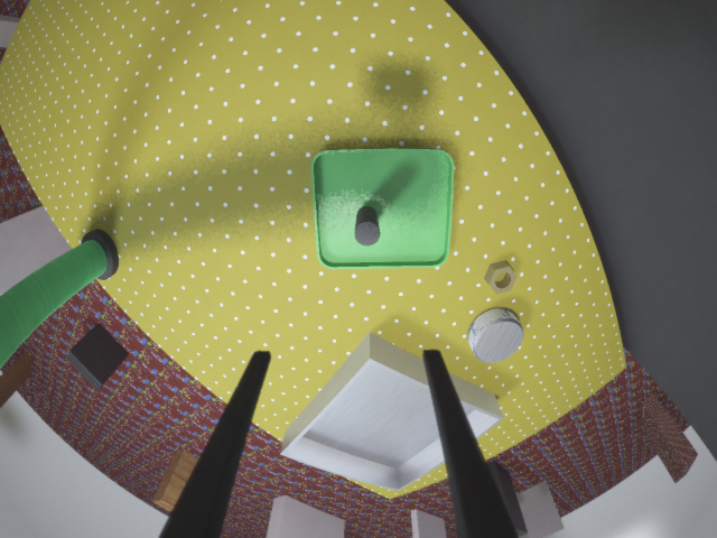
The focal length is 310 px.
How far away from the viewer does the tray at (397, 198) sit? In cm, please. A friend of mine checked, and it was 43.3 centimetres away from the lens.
43.3 centimetres
